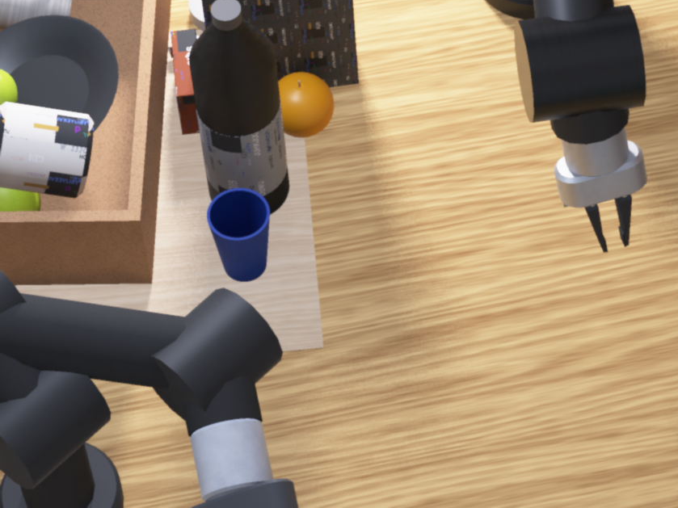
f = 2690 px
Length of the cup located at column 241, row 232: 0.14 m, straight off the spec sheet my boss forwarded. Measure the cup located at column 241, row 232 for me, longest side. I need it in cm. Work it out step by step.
Physical span ≈ 14.0 cm (given)
No estimate is needed, so the answer is 14.0 cm.
